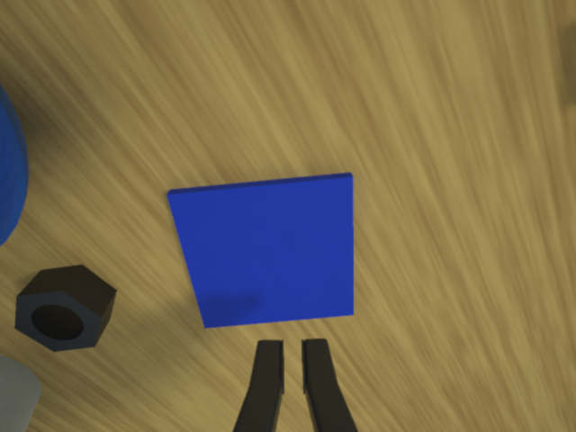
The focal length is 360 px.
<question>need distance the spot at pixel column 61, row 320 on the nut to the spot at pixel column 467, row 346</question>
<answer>about 23.7 centimetres</answer>
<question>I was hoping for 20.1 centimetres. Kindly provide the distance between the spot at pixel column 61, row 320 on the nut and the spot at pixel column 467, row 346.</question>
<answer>about 23.7 centimetres</answer>
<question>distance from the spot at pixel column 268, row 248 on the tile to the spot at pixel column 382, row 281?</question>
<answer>about 6.8 centimetres</answer>
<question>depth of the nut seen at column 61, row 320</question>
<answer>about 19.2 centimetres</answer>
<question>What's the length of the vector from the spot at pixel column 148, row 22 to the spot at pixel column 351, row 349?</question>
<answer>about 20.1 centimetres</answer>
